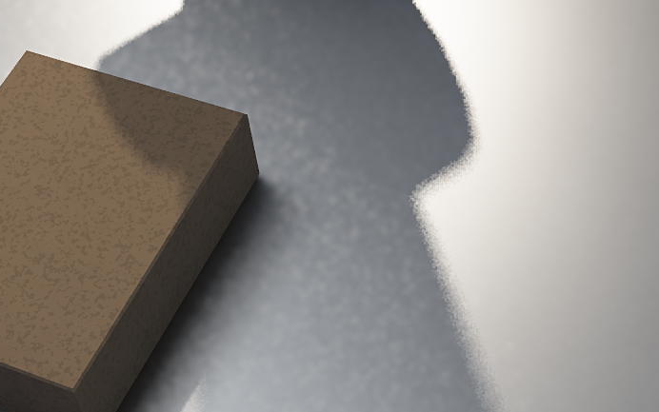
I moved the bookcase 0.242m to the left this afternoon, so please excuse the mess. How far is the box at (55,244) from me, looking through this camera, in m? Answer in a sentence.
The camera sees the box at (55,244) at a depth of 0.557m.
